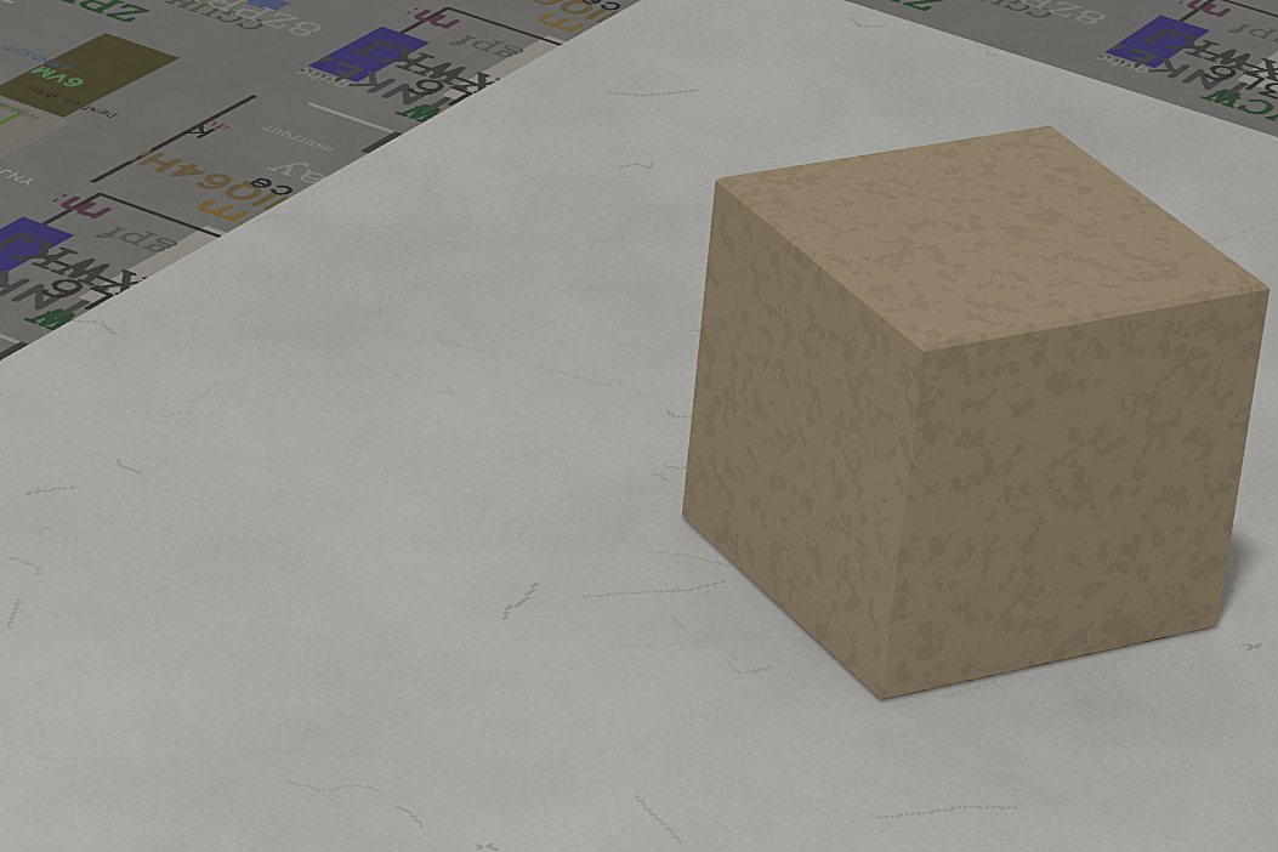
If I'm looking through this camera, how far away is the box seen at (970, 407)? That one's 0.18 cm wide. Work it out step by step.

0.18 cm can't be right, so I'll go by the picture.
Real span: about 9.1 cm
Edges: (694, 385), (1245, 441)
Span in pixels = sqrt((1245 - 694)^2 + (441 - 385)^2) = 554 px
Focal length: about 5230 px
Distance = focal length * real span / span in pixels = 5230 * 9.1 / 554 = 85.9 cm
